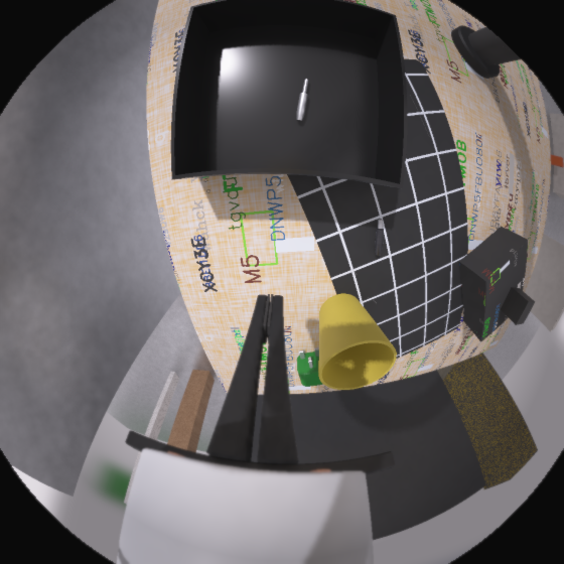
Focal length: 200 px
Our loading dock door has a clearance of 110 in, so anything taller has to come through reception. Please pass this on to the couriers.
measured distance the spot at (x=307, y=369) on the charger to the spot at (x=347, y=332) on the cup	5 in
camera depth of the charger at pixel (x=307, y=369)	10 in
